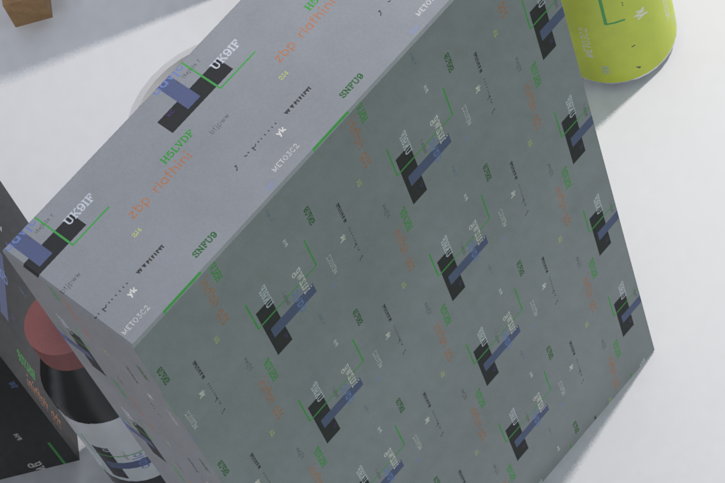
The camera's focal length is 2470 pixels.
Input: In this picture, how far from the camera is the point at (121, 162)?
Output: 73.8 centimeters, roughly.
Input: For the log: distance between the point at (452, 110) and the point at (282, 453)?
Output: It comes to 12.7 centimeters.
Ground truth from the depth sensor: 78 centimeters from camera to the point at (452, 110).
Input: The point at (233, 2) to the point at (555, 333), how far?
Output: 29.5 centimeters
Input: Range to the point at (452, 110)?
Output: From what you told me, 78 centimeters.
